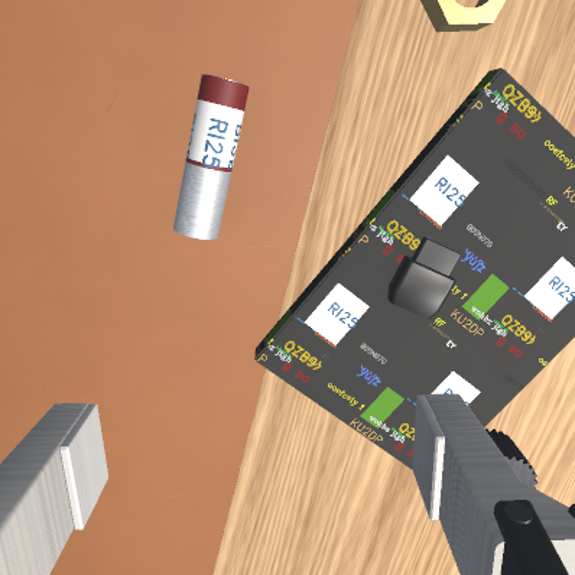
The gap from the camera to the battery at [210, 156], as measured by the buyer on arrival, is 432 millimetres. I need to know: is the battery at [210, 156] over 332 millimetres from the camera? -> yes
